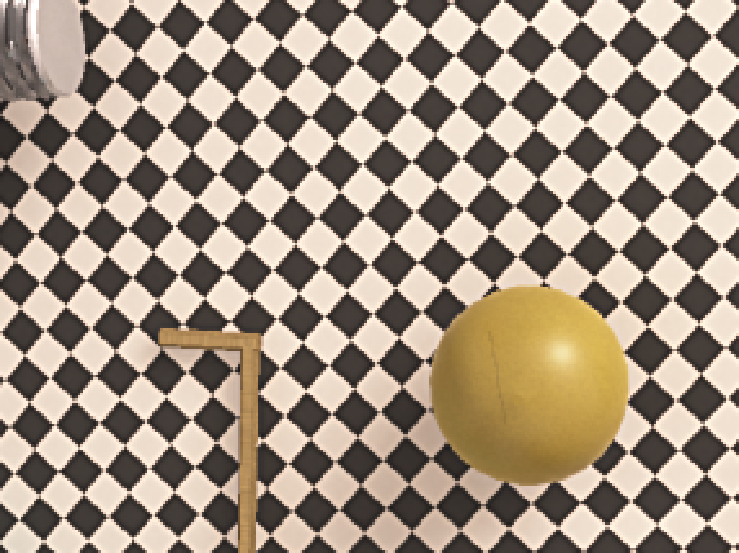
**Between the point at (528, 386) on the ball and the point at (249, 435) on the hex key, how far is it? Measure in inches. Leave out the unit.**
3.2

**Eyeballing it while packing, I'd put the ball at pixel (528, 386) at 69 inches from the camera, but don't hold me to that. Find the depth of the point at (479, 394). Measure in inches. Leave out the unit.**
11.2

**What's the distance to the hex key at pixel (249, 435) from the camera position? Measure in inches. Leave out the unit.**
13.2

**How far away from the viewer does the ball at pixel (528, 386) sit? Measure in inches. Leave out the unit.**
11

